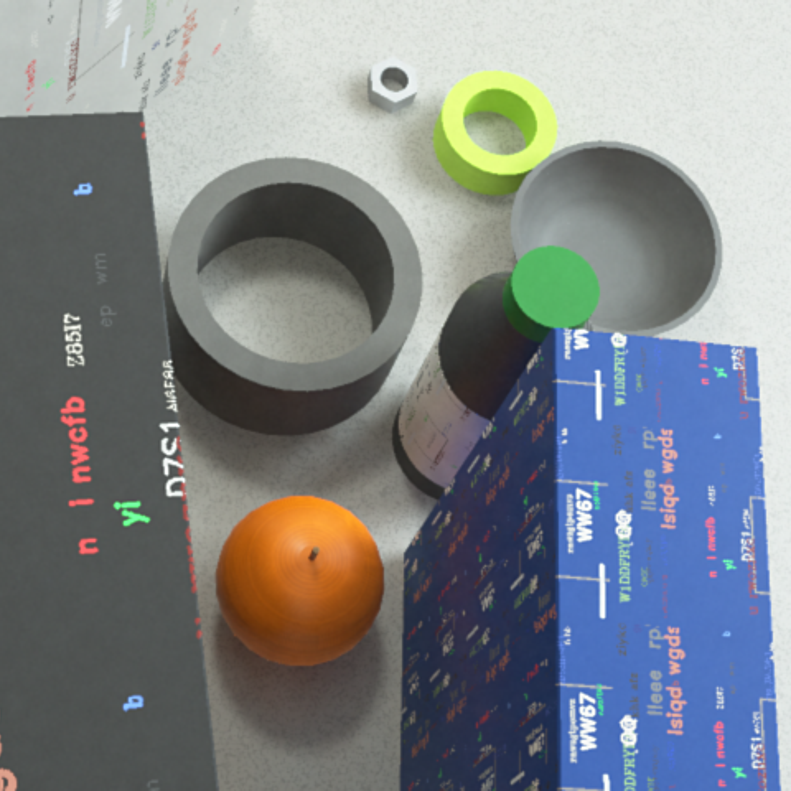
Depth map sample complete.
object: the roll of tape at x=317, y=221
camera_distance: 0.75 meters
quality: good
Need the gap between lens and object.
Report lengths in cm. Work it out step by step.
Distance ≈ 75.0 cm (given)
There's nothing to calculate: the depth is 75.0 cm.
